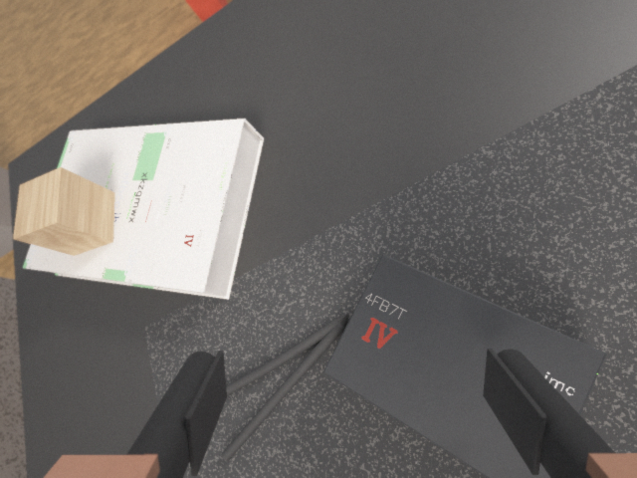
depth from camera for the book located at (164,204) 271 mm
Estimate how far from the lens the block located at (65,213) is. 248 mm
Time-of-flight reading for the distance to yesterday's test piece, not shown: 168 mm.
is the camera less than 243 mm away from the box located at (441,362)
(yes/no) yes
